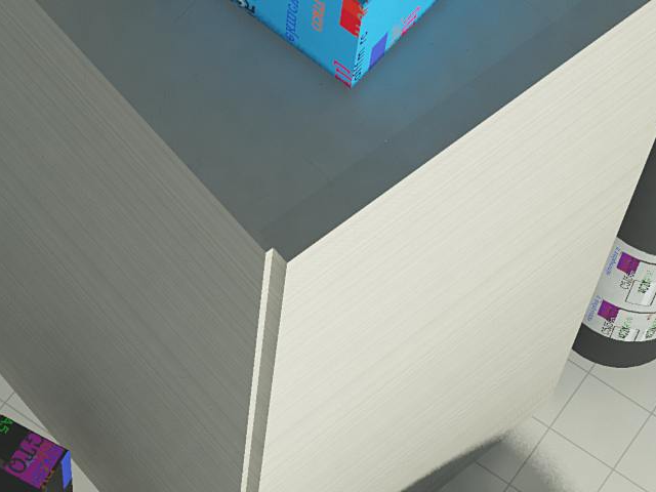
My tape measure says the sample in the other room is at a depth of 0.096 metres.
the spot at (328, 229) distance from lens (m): 0.9
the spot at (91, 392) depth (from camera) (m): 1.247
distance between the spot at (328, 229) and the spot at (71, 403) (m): 0.438
